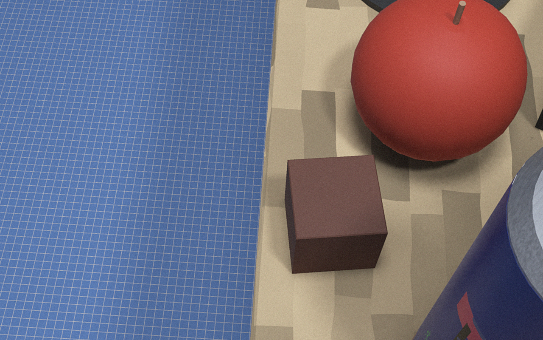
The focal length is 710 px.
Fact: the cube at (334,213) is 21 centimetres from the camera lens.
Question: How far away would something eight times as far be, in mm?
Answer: 1680 millimeters

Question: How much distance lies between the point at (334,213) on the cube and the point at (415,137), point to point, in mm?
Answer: 37 millimeters

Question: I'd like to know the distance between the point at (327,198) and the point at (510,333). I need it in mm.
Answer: 88 millimeters

